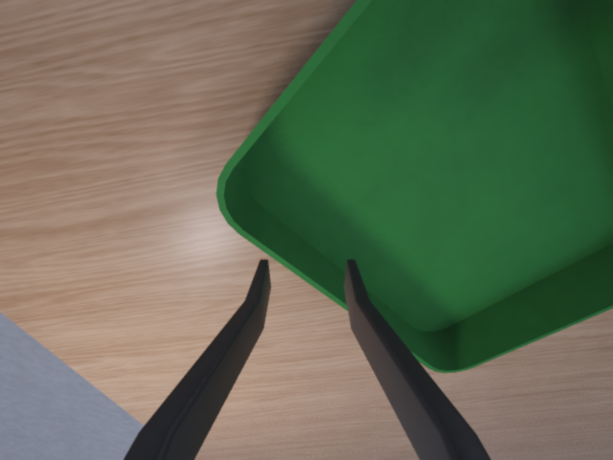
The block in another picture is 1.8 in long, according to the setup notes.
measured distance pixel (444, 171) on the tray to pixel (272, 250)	5.8 in.
